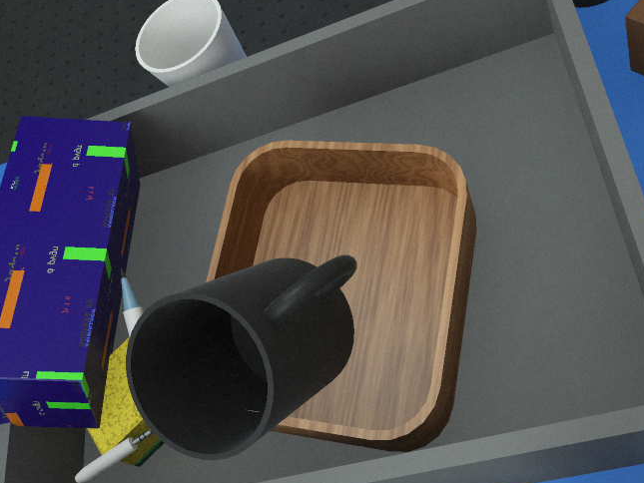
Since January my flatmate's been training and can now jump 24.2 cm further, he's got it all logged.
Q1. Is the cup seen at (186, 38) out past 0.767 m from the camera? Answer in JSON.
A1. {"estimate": false}

